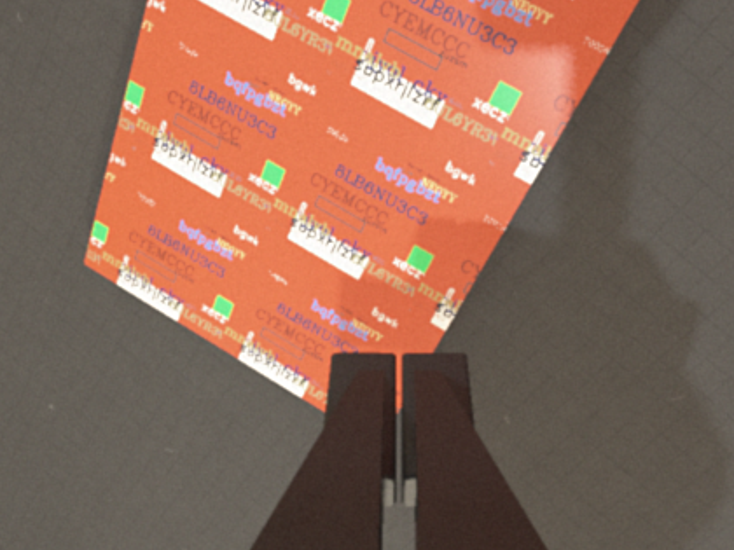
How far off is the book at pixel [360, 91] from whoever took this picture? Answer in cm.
17.8

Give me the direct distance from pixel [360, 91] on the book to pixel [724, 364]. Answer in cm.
12.5

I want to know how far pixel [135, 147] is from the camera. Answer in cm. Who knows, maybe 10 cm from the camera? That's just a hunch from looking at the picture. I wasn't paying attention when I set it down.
21

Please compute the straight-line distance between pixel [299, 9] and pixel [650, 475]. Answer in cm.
17

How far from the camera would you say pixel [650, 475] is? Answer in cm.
19.5

